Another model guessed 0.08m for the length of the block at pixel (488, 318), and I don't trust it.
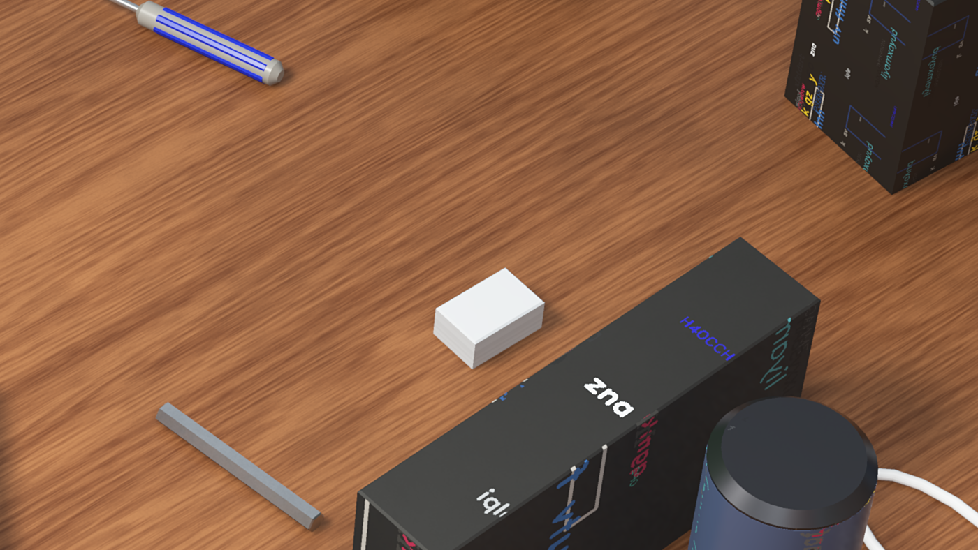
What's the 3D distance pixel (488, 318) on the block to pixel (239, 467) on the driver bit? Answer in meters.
0.11
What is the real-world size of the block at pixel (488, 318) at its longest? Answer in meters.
0.04
